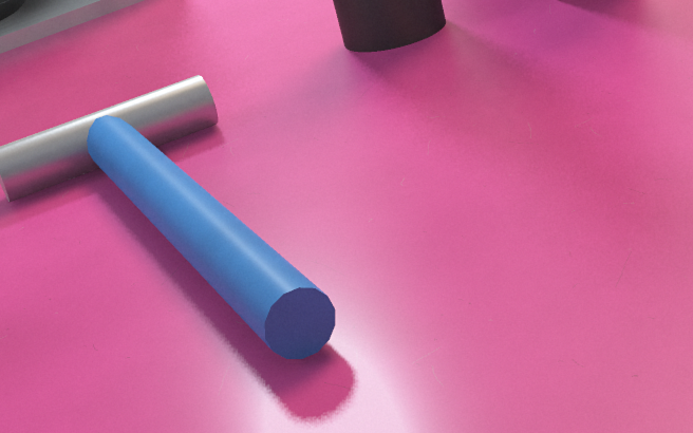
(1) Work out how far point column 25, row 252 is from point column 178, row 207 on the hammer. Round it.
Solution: 4 in
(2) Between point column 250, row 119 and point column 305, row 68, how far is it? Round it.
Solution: 3 in
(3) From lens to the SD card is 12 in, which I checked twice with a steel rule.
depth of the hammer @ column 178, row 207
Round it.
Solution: 20 in
